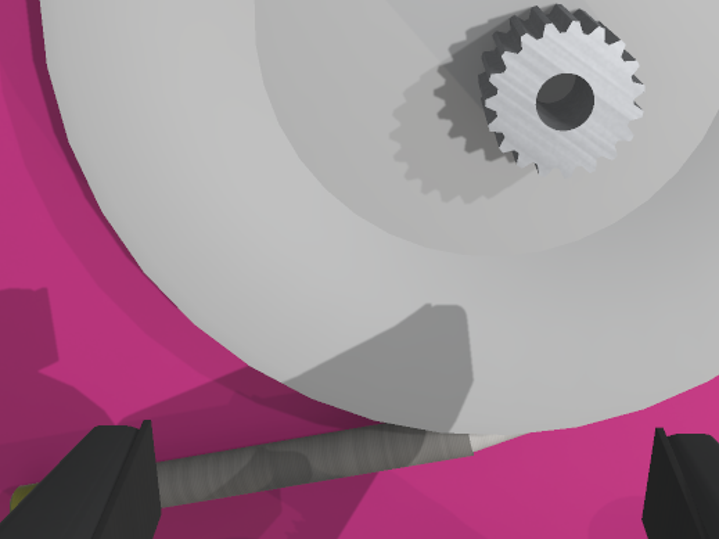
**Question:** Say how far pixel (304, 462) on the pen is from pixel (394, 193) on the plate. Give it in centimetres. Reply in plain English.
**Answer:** Measured point to point, pixel (304, 462) on the pen and pixel (394, 193) on the plate are 6 cm apart.

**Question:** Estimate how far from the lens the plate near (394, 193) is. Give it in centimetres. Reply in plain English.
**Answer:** The camera is separated from the plate near (394, 193) by 19 cm.

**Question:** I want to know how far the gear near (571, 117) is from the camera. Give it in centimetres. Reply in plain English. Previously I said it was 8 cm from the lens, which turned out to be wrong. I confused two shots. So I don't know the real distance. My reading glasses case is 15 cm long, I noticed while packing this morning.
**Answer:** The distance between the lens and the gear near (571, 117) is 17 cm.

